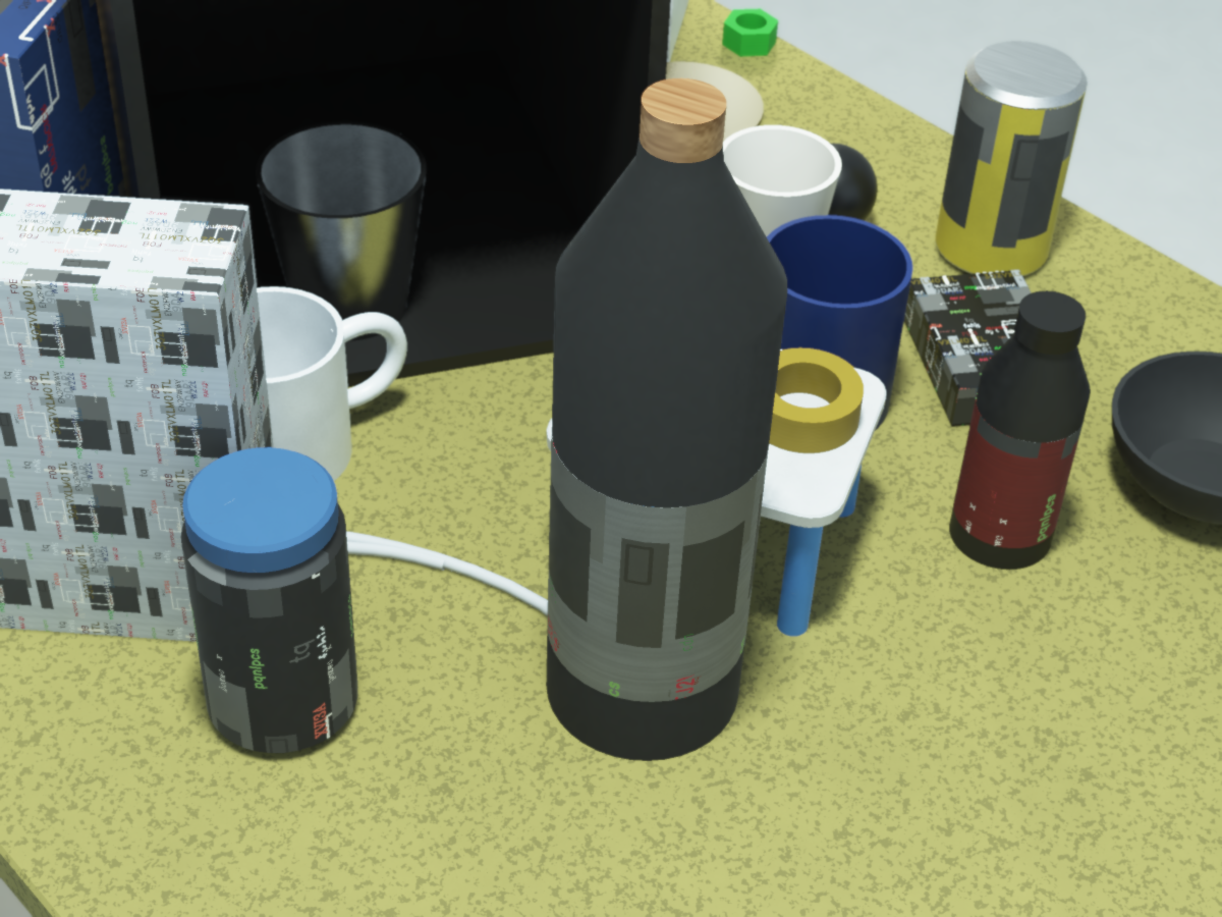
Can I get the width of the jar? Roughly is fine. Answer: Around 0.07 metres
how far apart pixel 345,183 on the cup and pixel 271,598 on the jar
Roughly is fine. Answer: Around 0.35 metres
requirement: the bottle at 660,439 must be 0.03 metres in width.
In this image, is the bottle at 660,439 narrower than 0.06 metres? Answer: No
